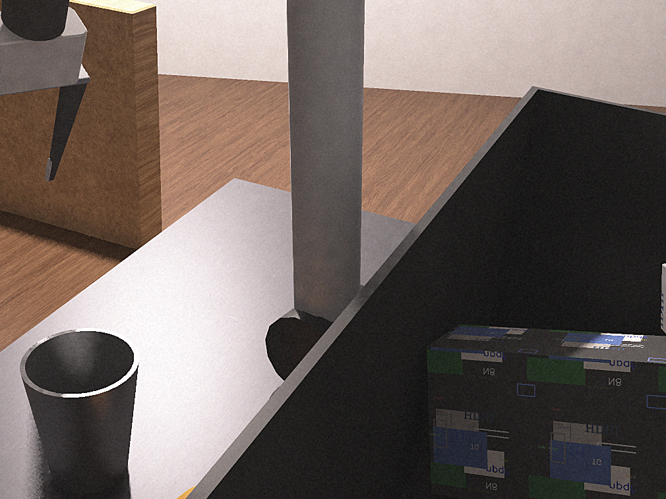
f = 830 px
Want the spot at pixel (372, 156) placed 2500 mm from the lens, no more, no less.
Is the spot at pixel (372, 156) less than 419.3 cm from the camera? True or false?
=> true
